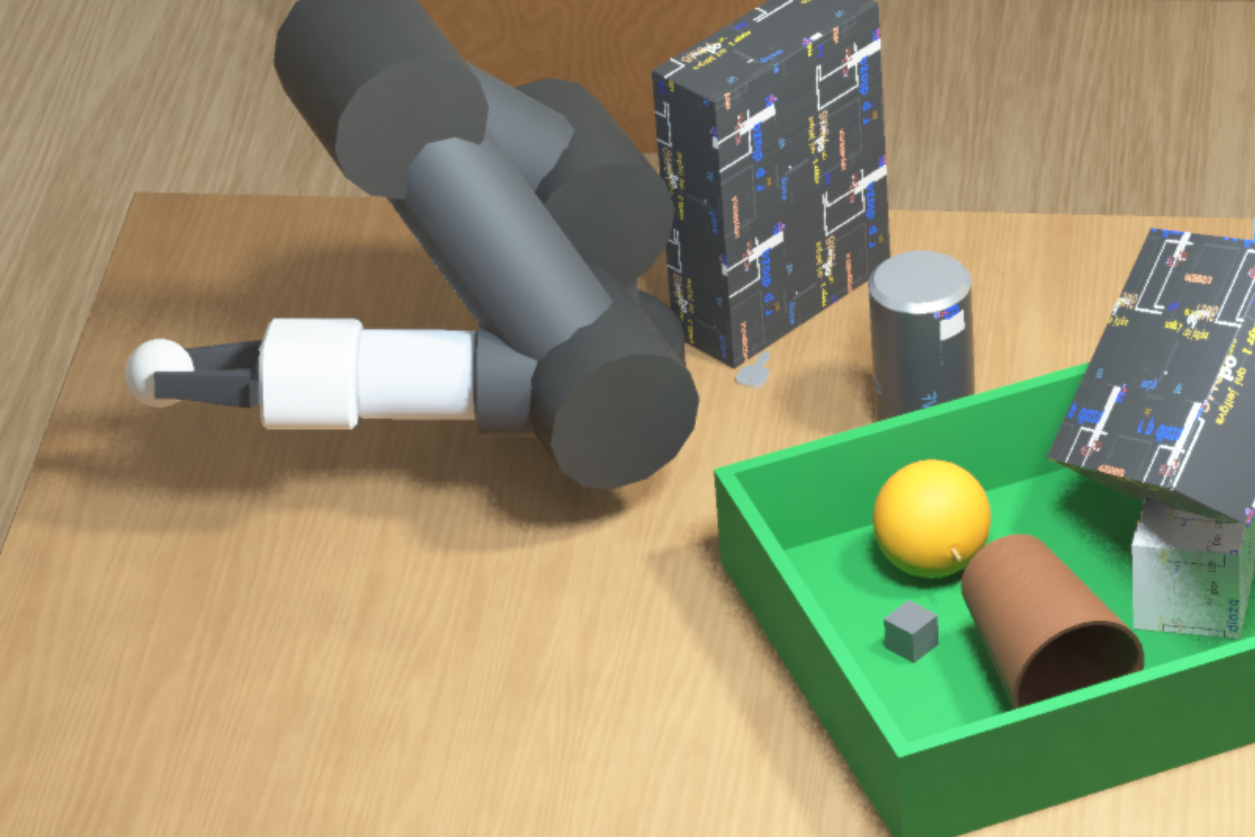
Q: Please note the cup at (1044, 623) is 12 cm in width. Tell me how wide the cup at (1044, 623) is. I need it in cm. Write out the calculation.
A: True span ~ 12.0 cm (given)
So the width is 12.0 cm.
